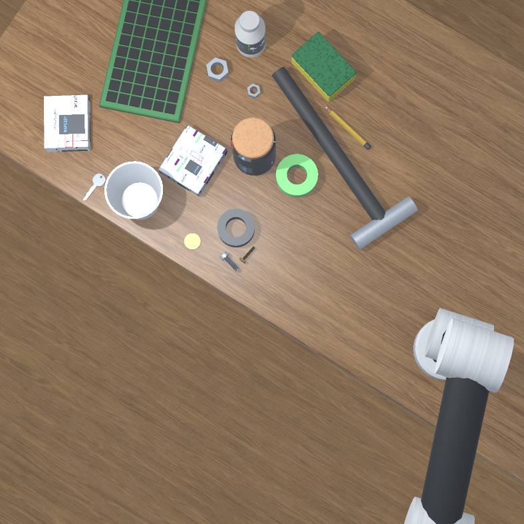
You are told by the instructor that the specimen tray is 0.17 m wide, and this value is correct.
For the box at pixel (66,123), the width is 0.07 m.
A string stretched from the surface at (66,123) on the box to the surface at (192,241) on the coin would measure 0.27 m.
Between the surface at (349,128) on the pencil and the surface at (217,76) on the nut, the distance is 0.22 m.
